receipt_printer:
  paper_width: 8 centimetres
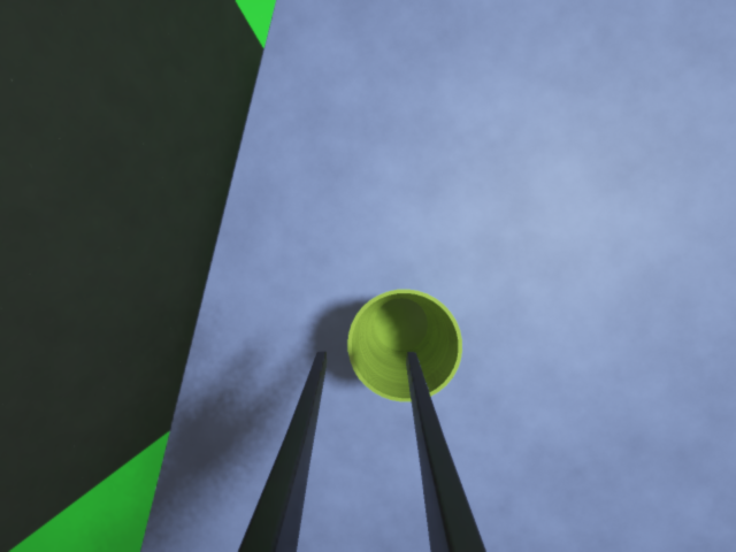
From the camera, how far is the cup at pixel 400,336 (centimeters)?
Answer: 32.2 centimetres
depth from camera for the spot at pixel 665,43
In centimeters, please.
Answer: 29.6 centimetres
